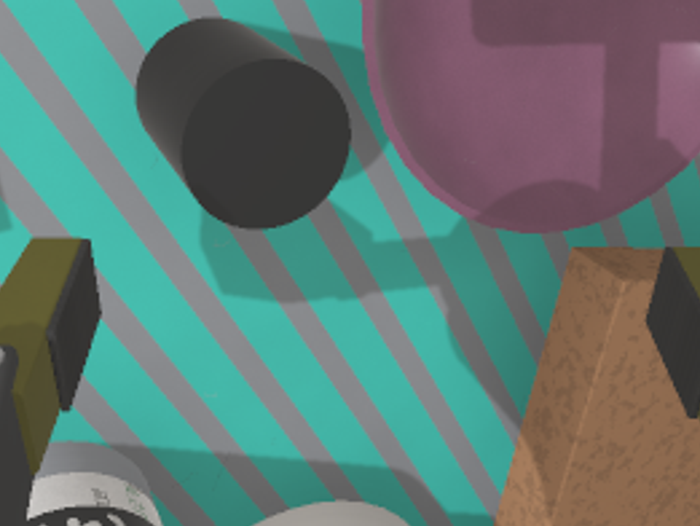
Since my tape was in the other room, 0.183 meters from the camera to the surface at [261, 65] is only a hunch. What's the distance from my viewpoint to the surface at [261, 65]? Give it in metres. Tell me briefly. About 0.191 meters.
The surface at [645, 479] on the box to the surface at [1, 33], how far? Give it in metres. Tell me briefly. Around 0.267 meters, point to point.
